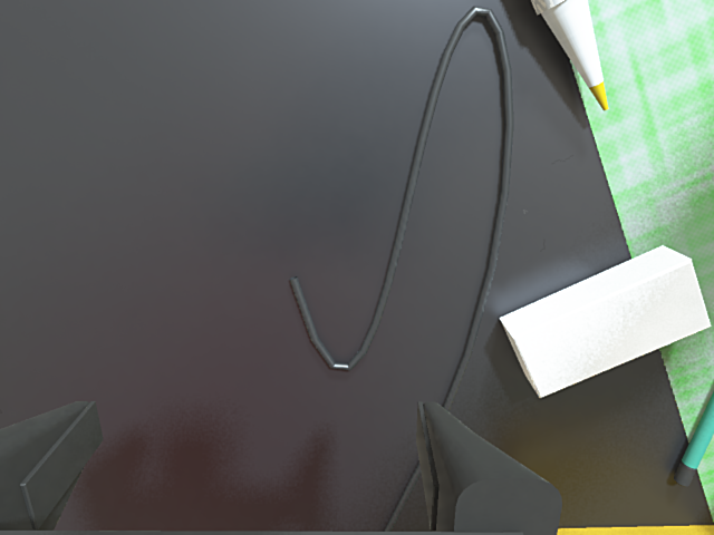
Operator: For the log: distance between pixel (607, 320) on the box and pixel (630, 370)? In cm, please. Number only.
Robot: 5
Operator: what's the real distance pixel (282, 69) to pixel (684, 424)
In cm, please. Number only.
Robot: 25.2
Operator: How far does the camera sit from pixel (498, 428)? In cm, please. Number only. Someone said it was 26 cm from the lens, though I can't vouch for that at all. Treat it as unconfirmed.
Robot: 24.9
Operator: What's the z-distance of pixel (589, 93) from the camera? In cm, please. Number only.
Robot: 19.8
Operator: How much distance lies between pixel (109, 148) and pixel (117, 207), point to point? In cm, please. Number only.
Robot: 2.4
